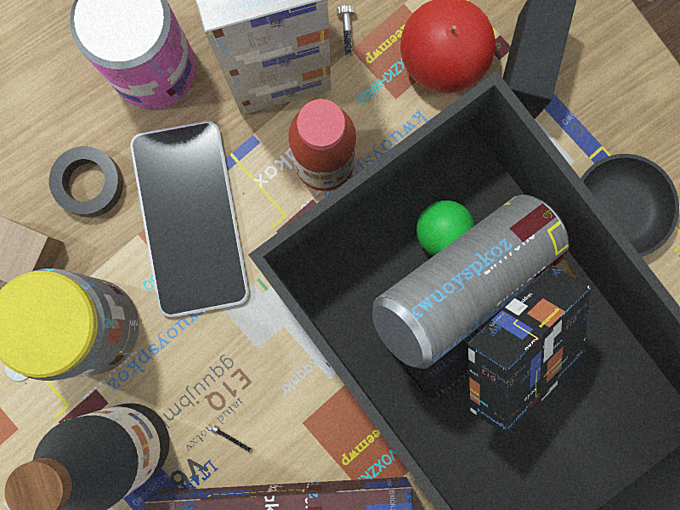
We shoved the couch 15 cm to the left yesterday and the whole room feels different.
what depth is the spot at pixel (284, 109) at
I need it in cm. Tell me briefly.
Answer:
75.6 cm.
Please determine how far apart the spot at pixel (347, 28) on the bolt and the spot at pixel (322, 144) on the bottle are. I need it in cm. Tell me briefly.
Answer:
approx 17.3 cm
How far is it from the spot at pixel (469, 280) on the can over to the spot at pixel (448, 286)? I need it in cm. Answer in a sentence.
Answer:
I get 1.5 cm.
